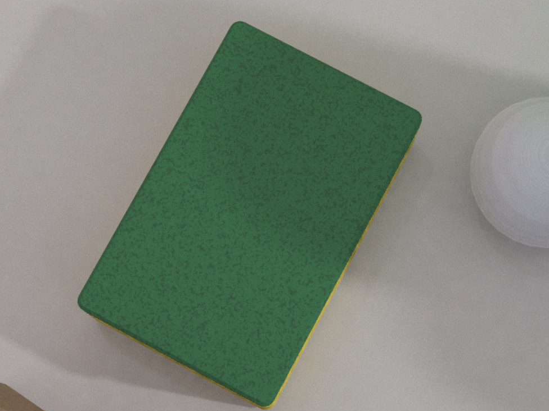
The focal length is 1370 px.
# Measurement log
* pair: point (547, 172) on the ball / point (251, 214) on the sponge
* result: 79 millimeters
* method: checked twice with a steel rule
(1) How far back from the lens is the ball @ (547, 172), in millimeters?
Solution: 356 millimeters.
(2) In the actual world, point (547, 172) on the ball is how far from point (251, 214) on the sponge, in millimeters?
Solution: According to the information above, 79 millimeters.
